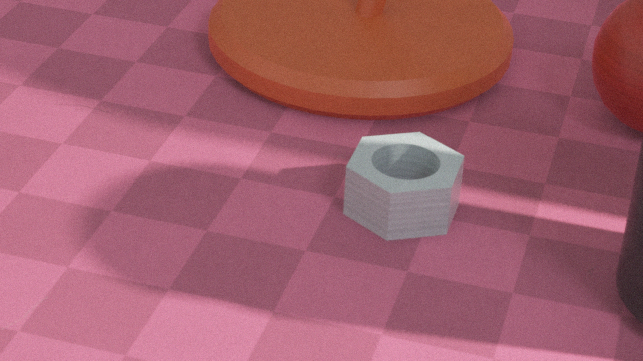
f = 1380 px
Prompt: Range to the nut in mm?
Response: approx. 481 millimeters

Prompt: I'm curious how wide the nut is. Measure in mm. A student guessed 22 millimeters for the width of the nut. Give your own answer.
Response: approx. 42 millimeters

